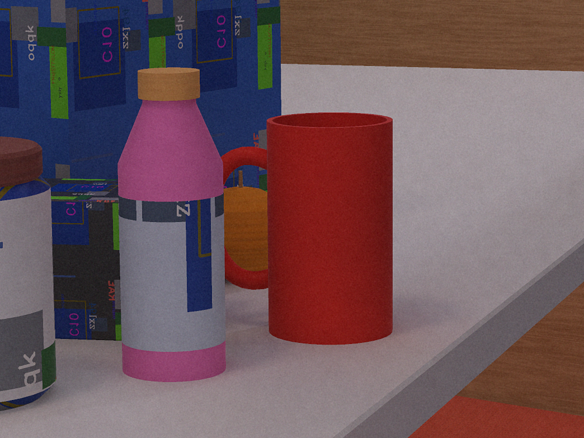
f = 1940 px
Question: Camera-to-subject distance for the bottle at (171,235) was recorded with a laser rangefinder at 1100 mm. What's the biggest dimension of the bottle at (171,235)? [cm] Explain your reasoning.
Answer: Distance from the camera = 110.0 cm (as stated)
Endpoints: (168, 67), (174, 382)
Apparent size = sqrt((174 - 168)^2 + (382 - 67)^2) = 315 px
Real size = distance from the camera * apparent size / focal length = 110.0 * 315 / 1940 = 17.9 cm
